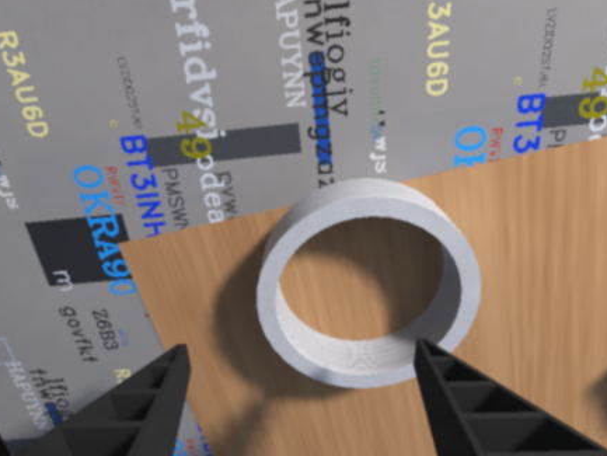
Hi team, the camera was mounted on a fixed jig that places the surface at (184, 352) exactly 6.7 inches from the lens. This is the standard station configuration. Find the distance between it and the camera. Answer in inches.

6.7 inches

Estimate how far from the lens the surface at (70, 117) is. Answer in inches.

8 inches

